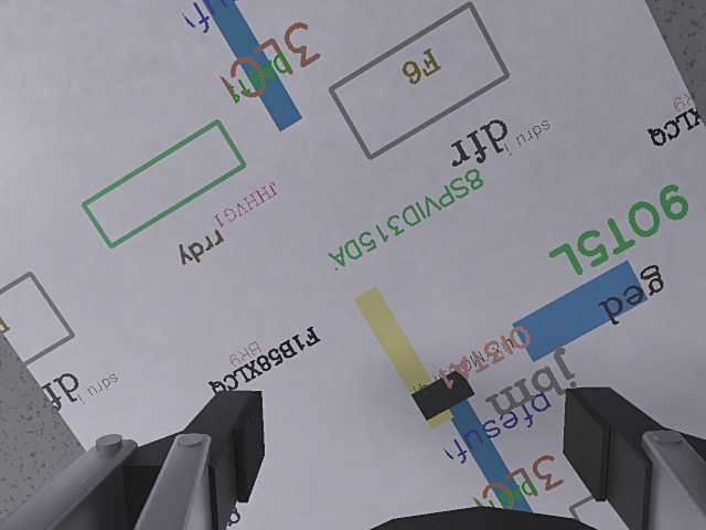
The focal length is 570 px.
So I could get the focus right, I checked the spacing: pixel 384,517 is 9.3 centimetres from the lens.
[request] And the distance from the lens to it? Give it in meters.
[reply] 0.093 m
